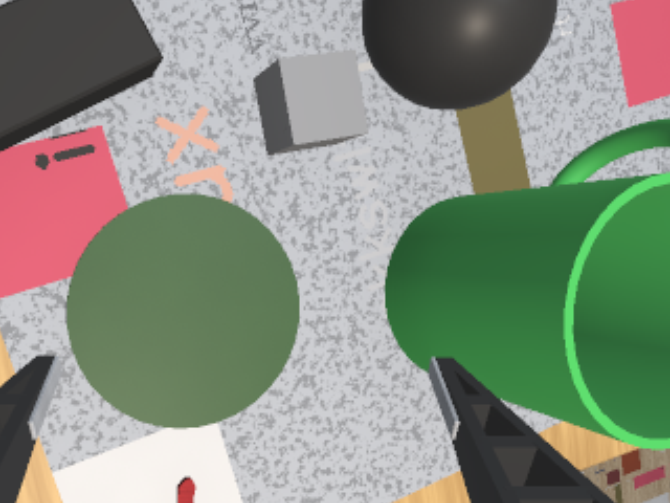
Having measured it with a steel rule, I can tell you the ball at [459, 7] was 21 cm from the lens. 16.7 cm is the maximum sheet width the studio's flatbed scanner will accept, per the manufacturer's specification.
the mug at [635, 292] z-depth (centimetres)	25.4
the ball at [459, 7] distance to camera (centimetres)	21
